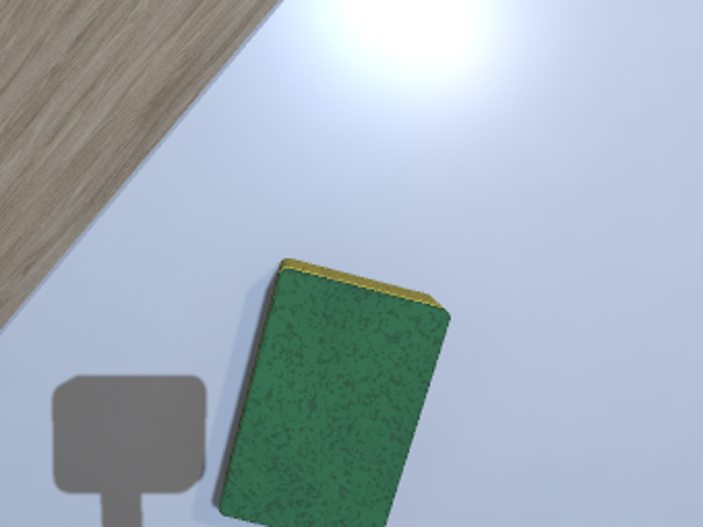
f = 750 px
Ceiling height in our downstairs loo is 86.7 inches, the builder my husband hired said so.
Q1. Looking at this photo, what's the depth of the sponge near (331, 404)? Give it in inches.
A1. 11.7

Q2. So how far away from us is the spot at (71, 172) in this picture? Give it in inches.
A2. 41.4

